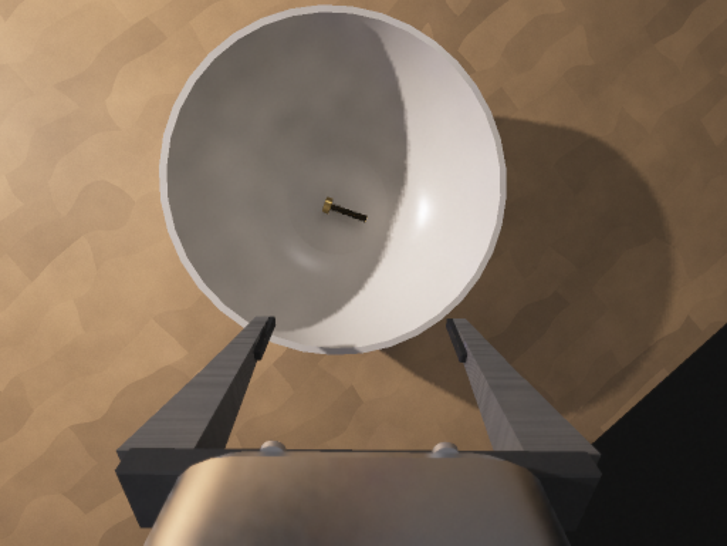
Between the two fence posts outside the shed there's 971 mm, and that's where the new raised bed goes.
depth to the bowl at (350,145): 204 mm
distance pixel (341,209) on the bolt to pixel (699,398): 1242 mm
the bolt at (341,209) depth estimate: 199 mm
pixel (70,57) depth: 191 mm
